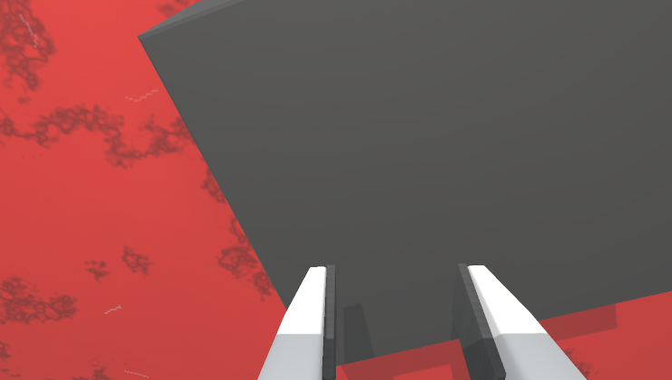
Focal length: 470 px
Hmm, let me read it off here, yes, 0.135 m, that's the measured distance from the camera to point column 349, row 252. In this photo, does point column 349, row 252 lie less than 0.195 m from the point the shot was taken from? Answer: yes
